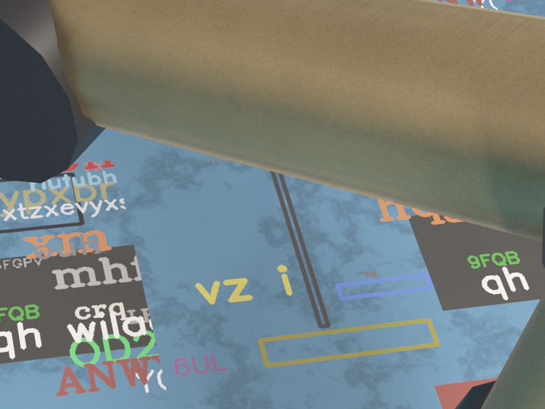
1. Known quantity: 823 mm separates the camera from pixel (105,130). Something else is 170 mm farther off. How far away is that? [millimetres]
993 mm
